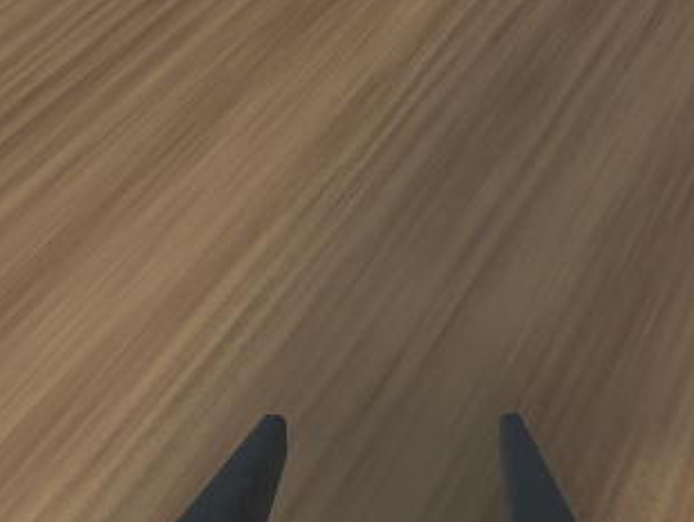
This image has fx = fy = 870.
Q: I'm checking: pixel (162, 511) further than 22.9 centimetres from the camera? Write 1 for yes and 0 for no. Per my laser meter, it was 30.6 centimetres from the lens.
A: 1
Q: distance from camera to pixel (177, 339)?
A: 35.1 centimetres
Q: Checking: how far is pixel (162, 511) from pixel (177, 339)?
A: 7 centimetres
